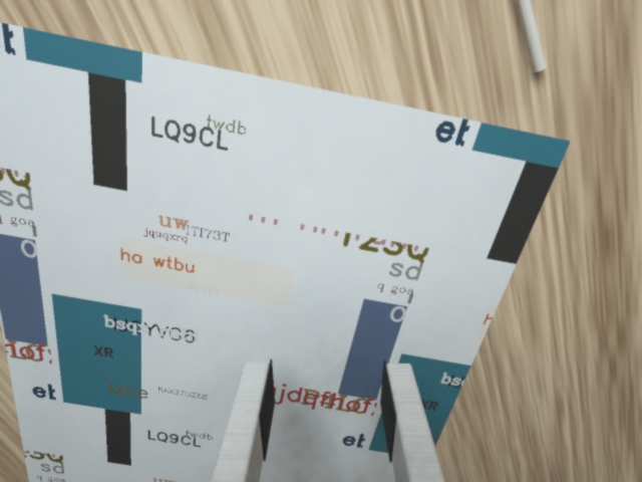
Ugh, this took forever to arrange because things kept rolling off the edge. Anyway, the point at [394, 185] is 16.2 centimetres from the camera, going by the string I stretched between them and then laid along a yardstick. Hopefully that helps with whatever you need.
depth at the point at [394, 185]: 16.2 centimetres.
